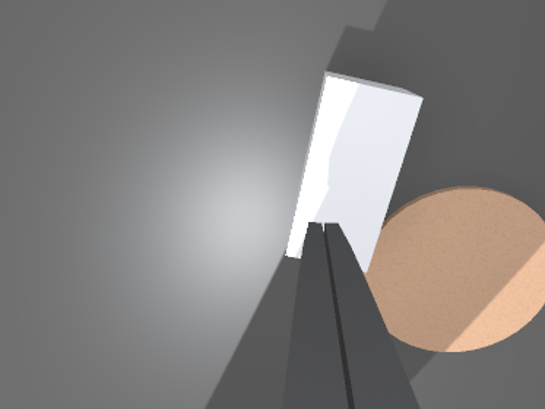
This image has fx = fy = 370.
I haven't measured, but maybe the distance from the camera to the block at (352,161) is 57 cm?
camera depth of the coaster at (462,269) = 19.6 cm
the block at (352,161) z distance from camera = 14.8 cm
